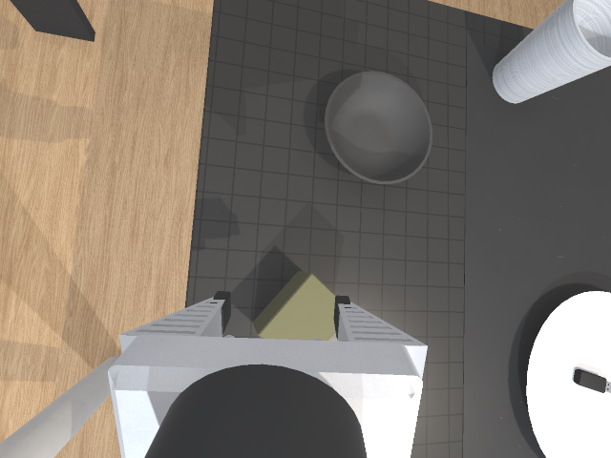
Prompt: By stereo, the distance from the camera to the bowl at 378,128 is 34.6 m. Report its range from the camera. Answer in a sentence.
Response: That 34.6 m doesn't fit this picture. I'd estimate 34.6 centimeters.

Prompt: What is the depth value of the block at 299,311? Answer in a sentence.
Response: The block at 299,311 sits about 25.4 centimeters away.

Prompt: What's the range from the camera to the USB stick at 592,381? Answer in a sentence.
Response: I'd say 36.6 centimeters.

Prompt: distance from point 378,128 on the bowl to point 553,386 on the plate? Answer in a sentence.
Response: They're about 35.5 centimeters apart.

